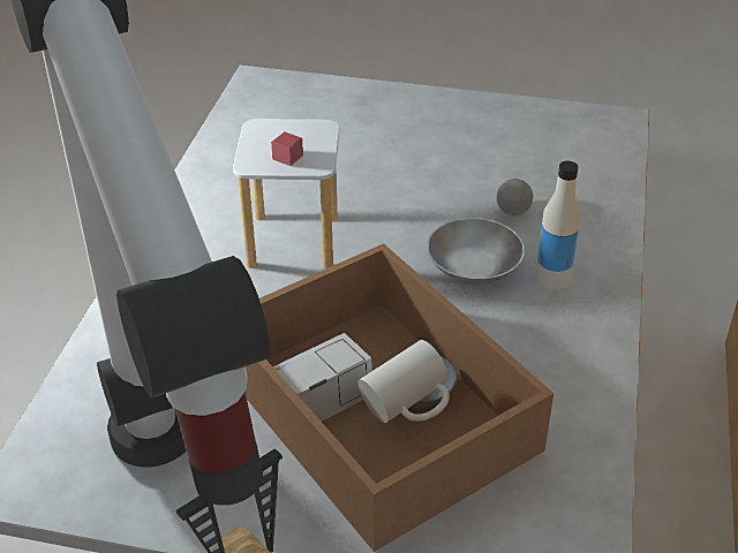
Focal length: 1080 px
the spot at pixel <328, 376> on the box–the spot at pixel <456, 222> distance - 0.47 m.
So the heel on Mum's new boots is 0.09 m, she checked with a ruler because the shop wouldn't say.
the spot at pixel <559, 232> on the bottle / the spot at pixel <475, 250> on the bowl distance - 0.2 m.
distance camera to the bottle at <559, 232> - 1.74 m.
